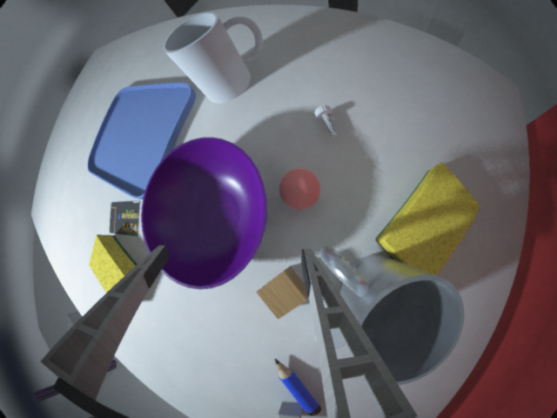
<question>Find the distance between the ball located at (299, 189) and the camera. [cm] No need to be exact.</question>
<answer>18</answer>
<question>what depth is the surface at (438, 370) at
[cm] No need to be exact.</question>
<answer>16</answer>
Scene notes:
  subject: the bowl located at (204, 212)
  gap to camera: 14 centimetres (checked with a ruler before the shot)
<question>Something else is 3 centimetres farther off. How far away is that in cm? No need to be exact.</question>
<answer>17</answer>
